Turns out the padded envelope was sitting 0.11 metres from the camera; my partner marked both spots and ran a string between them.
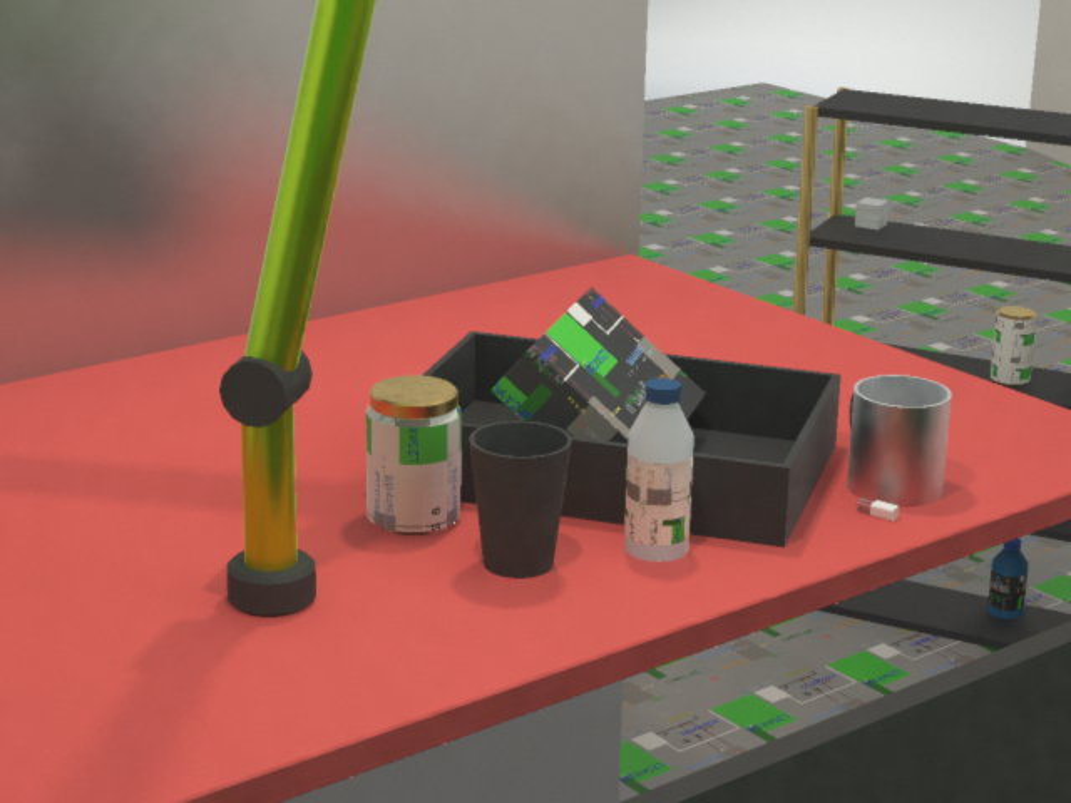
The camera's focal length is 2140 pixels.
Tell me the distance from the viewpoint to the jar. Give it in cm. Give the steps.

True size ~ 8.0 cm
Edge pixels: (367, 455), (459, 455)
Size in the image = 459 - 367 = 92 px
Distance = focal length * true size / size in the image = 2140 * 8.0 / 92 = 186.1 cm
